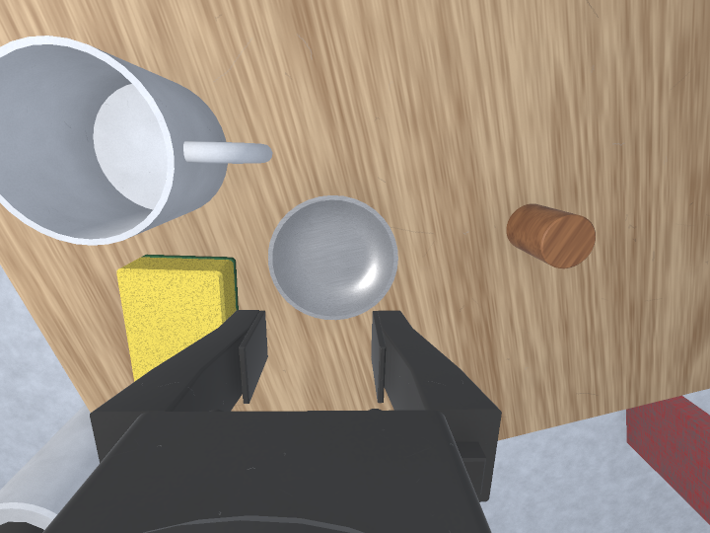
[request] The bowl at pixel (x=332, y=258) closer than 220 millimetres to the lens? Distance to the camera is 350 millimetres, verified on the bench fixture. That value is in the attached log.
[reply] no
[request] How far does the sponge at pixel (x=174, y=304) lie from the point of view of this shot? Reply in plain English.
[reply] 311 millimetres from the camera.
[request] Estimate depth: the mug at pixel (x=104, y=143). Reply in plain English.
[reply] The depth is 307 millimetres.
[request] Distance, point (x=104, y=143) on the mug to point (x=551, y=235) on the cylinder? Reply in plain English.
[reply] It comes to 387 millimetres.
